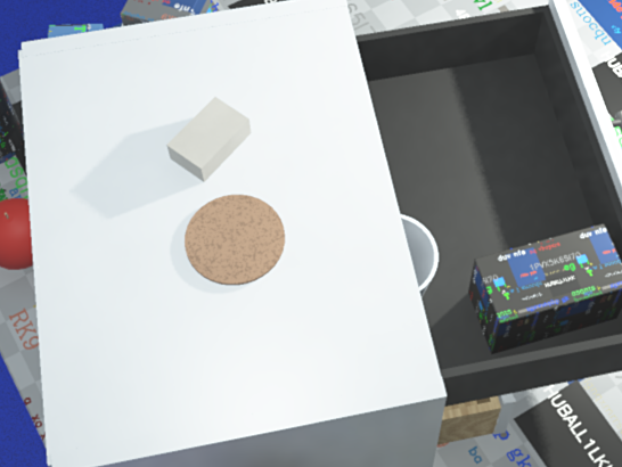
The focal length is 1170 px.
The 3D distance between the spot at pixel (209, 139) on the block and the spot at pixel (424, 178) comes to 9.7 inches.
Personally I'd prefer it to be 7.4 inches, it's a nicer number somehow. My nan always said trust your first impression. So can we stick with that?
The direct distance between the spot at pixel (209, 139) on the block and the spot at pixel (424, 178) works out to 9.7 inches.
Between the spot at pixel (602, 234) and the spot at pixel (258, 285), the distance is 12.7 inches.
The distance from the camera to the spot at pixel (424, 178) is 47.1 inches.
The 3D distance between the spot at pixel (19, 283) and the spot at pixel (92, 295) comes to 12.3 inches.
